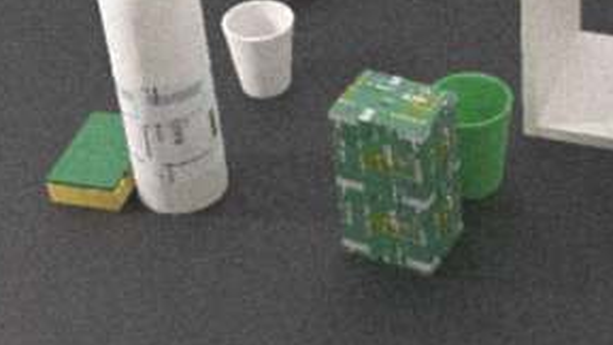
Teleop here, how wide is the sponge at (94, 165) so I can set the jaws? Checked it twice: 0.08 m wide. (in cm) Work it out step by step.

Real size = 8.0 cm (your figure)
Answer: 8.0 cm
